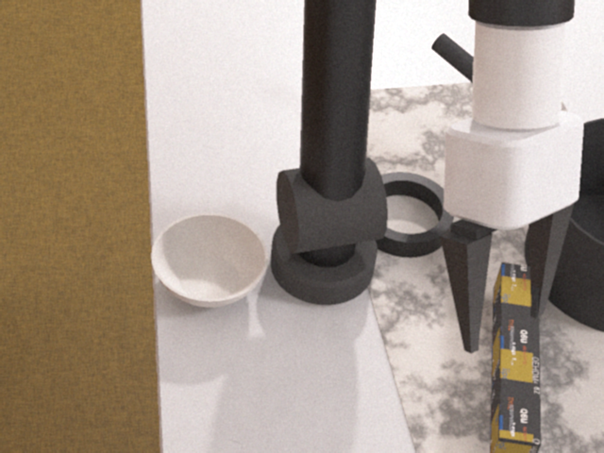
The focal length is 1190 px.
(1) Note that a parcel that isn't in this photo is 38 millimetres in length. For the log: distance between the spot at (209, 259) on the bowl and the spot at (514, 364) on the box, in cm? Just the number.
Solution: 32.1
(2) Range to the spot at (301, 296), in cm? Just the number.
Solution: 116.4
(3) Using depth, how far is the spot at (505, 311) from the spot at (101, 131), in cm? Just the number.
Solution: 150.6
